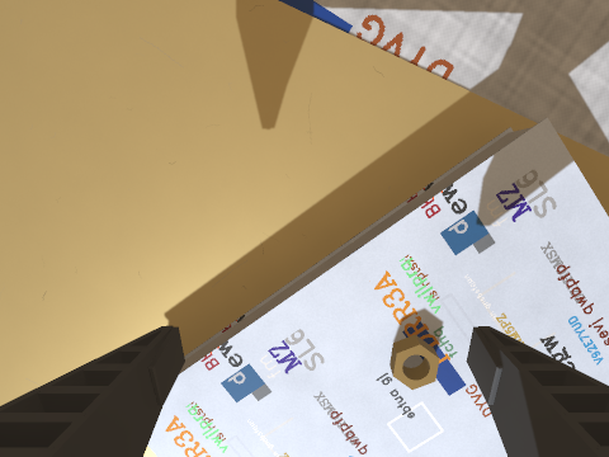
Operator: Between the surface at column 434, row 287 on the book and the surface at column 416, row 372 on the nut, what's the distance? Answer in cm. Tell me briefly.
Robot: approx 3.4 cm
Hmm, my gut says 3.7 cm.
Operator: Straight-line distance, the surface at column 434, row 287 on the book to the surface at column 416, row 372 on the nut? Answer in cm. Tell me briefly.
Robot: About 3.4 cm.
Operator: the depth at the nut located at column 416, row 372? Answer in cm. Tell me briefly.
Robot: Approximately 13.4 cm.
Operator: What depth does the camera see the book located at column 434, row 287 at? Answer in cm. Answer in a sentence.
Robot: That's 13.2 cm.
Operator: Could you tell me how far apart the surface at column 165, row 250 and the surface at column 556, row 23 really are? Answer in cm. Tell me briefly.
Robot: Looks like 19.6 cm.
